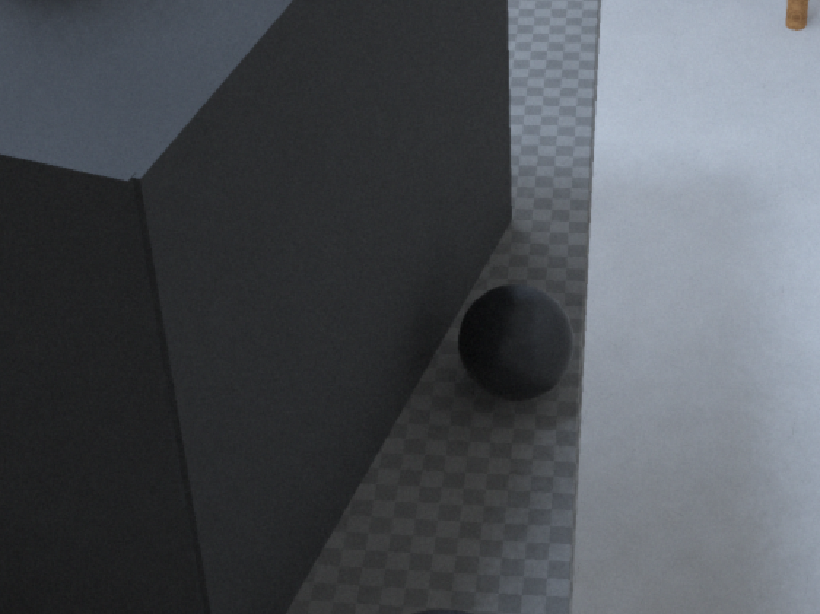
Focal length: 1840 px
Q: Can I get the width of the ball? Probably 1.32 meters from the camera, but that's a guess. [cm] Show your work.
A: Distance ~ 104.0 cm
Endpoints: (458, 342), (572, 342)
Size in pixels = 572 - 458 = 114 px
Physical size = distance * size in pixels / focal length = 104.0 * 114 / 1840 = 6.4 cm
